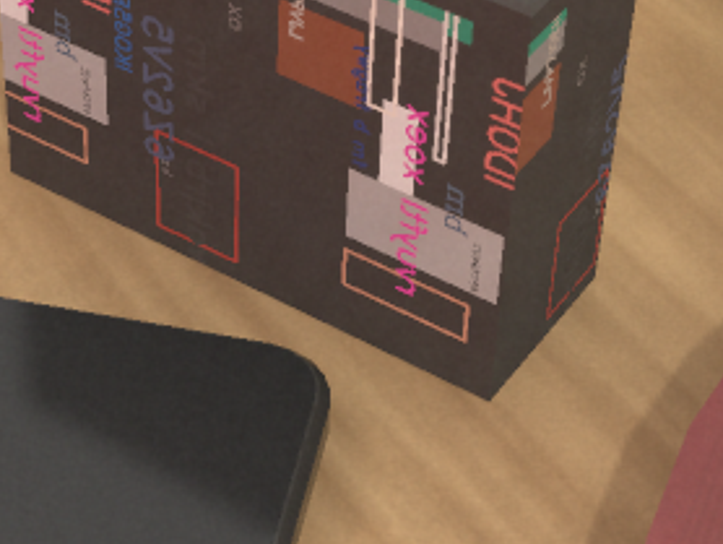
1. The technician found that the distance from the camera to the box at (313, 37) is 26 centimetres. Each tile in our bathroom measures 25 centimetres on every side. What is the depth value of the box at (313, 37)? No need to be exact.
Based on your figure, 26 centimetres.
